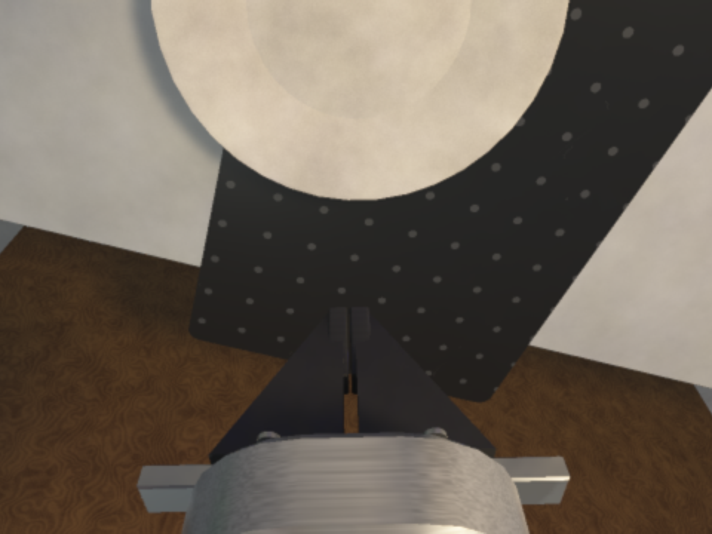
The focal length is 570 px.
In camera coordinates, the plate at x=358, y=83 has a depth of 13.4 in.
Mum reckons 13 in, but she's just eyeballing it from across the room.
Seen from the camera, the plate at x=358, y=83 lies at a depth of 13.4 in.
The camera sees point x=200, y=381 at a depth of 28.2 in.
